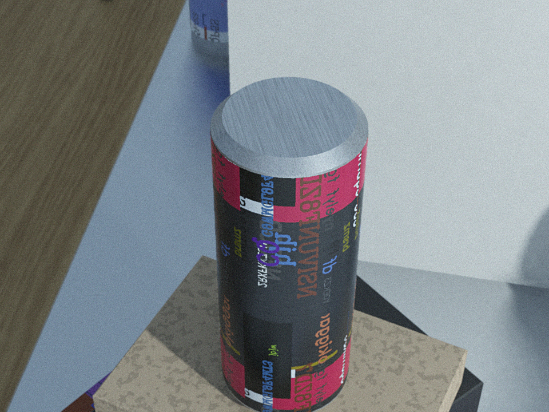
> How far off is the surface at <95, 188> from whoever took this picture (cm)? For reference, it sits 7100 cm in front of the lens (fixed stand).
Roughly 204.2 cm. The 7100 cm figure must have the wrong number or unit.
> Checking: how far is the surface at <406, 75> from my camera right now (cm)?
~59.4 cm
